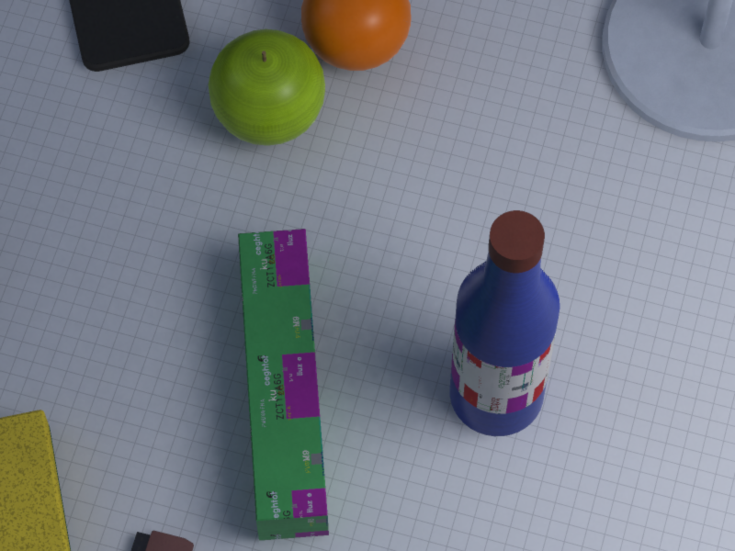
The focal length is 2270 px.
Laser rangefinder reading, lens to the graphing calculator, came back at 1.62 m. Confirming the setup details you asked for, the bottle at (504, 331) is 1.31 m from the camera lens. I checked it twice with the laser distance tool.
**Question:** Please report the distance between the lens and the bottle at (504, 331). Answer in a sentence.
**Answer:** That's given as 1.31 m.

